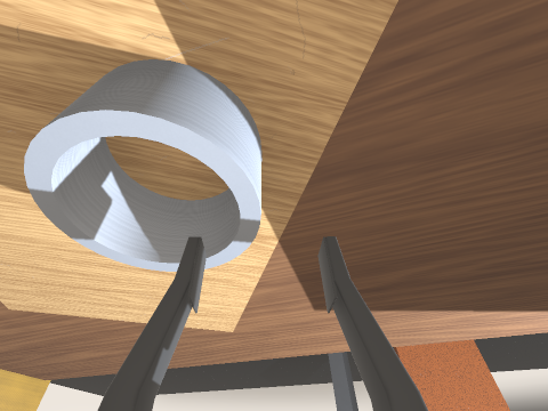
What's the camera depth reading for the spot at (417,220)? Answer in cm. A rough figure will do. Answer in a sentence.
The camera is separated from the spot at (417,220) by 19 cm.
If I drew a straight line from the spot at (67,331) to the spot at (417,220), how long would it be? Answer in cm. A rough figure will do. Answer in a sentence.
The distance from the spot at (67,331) to the spot at (417,220) is 43 cm.
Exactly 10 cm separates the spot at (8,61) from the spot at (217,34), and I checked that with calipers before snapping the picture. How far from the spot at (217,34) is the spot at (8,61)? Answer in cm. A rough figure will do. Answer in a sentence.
The segment joining the spot at (8,61) and the spot at (217,34) has a length of 10 cm.
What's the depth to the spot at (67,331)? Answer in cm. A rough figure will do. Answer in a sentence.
The camera is separated from the spot at (67,331) by 36 cm.
